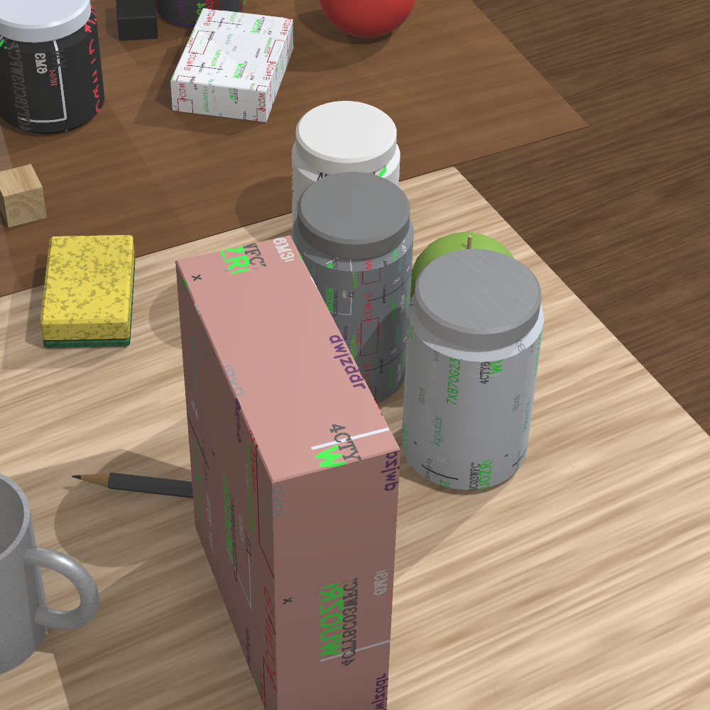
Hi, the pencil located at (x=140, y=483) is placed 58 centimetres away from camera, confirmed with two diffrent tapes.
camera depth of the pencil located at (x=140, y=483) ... 58 centimetres
